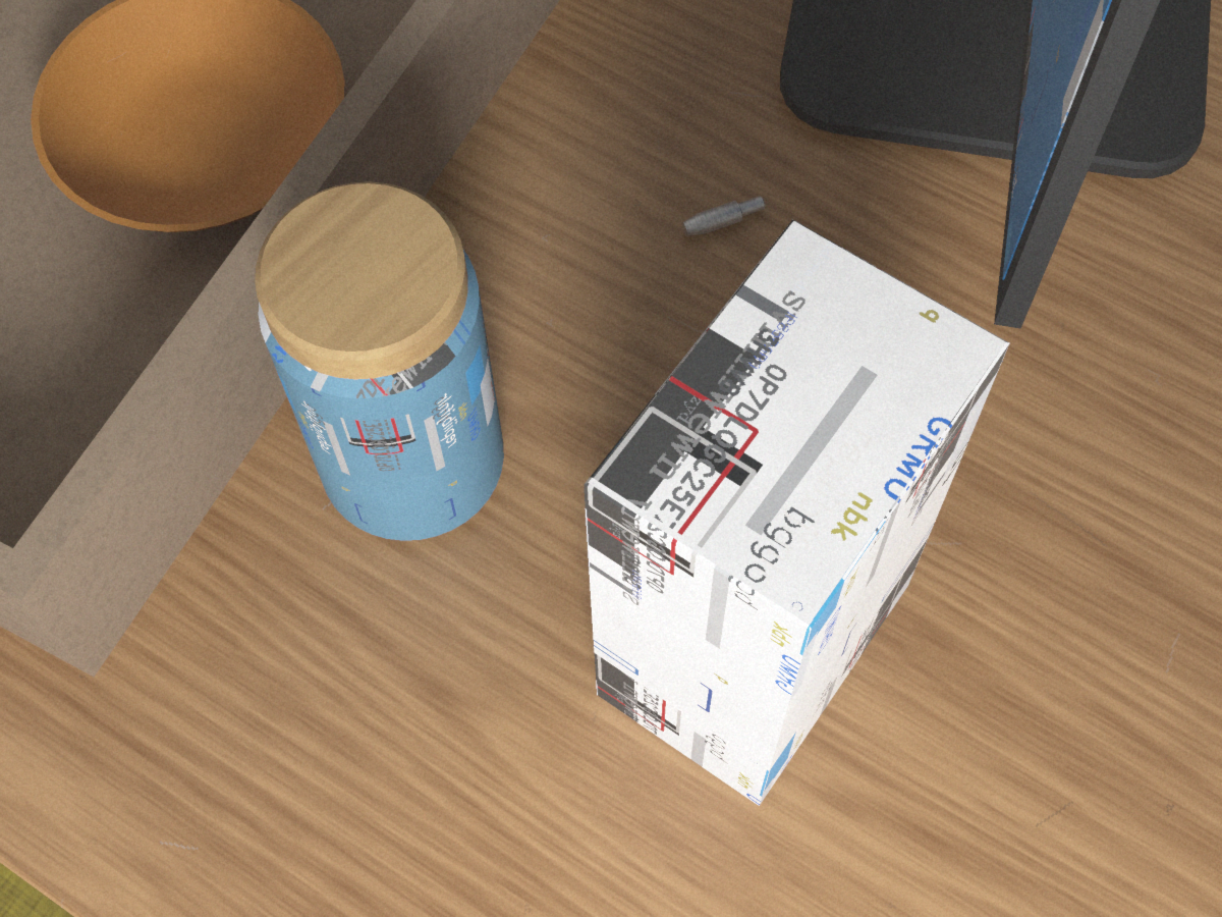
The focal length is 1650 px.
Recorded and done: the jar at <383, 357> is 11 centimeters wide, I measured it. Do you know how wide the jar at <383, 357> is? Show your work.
Actual size = 11.0 cm (given)
So the width is 11.0 cm.
